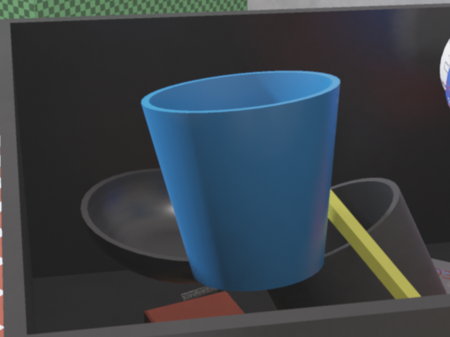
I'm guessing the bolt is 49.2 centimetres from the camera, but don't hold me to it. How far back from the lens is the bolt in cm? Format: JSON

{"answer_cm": 59.9}

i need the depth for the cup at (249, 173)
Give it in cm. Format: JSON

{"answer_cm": 36.1}

